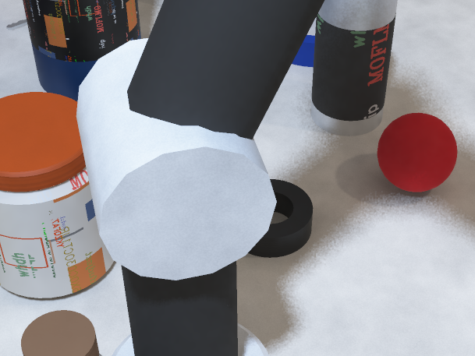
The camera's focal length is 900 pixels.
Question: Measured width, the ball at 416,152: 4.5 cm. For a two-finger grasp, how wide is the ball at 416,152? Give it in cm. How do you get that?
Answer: Real size ≈ 4.5 cm, as given
No estimate is needed, so the answer is 4.5 cm.
